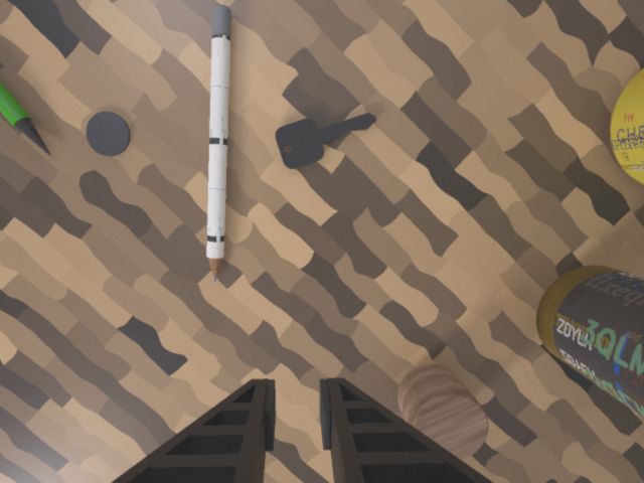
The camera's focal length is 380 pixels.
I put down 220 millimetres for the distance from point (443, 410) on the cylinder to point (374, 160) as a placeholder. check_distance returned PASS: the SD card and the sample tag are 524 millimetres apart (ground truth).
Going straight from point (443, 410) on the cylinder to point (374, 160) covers 132 millimetres.
